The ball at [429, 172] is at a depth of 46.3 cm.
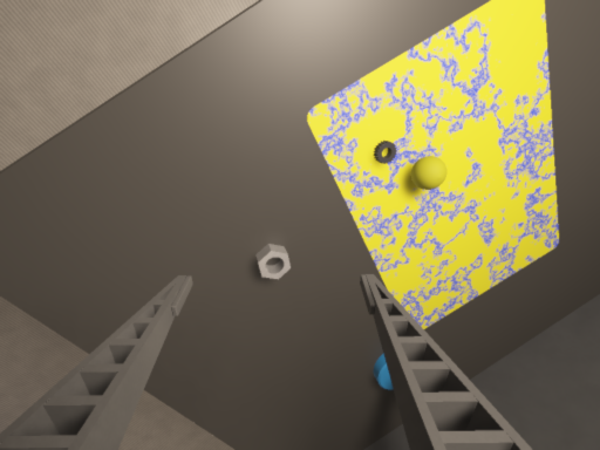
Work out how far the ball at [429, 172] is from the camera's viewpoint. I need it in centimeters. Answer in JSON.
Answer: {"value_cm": 46.3}
